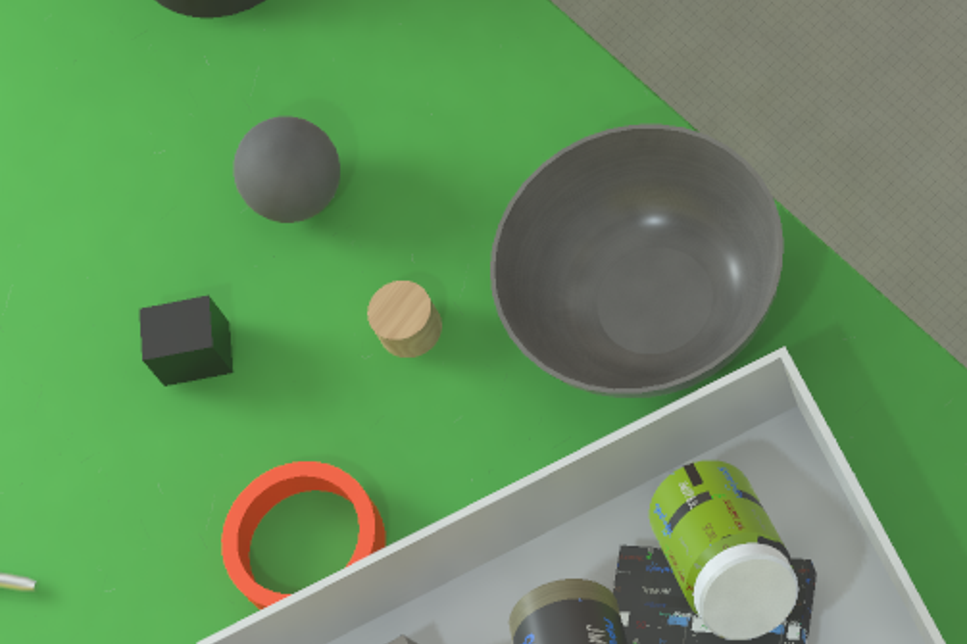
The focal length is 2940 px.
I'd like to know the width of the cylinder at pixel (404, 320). I'd estimate 0.04 m.
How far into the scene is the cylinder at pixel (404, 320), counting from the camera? I'd estimate 1.8 m.
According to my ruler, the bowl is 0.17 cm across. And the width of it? That 0.17 cm doesn't fit this picture. I'd estimate 0.17 m.
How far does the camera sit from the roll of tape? It's roughly 1.79 m from the lens.
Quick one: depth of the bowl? Depth: 1.82 m.
